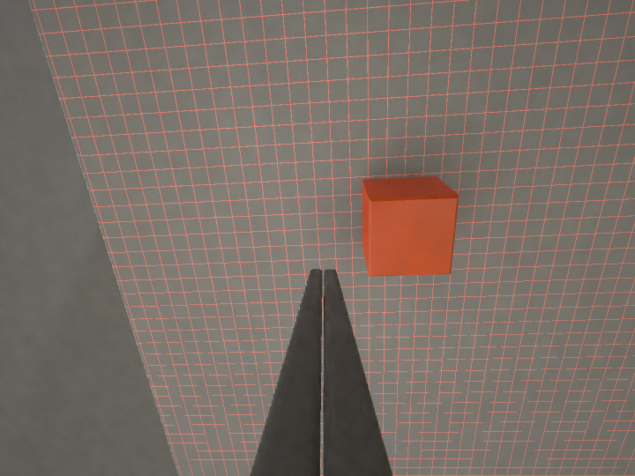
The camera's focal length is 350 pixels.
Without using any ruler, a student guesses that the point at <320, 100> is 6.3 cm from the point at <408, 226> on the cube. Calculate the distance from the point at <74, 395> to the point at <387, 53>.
169.3 cm
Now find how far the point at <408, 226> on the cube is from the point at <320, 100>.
7.6 cm
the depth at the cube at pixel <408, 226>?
15.6 cm
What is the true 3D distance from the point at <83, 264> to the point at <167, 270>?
113.9 cm
